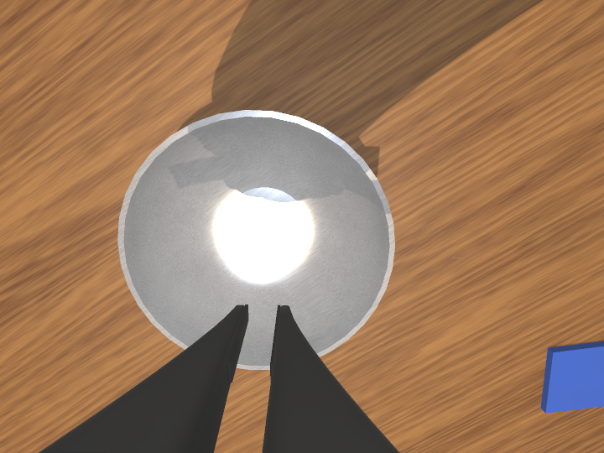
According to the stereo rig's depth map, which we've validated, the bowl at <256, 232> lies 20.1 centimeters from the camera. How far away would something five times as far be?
100.5 centimeters
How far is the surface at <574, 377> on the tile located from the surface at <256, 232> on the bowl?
25.7 centimeters
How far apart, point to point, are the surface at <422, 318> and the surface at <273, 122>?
16.7 centimeters
